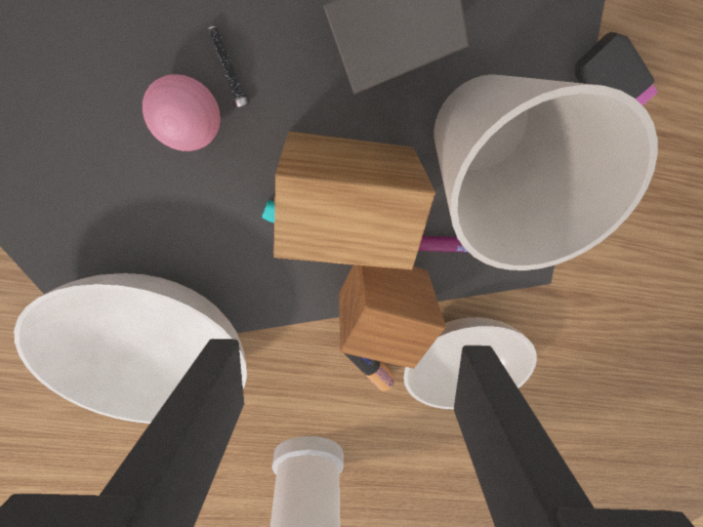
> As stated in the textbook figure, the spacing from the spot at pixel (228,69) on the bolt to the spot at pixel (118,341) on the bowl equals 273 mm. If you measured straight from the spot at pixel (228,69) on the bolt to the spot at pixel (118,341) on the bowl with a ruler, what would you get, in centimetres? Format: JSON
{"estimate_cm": 27.3}
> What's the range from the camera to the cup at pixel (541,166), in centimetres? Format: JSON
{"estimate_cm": 23.3}
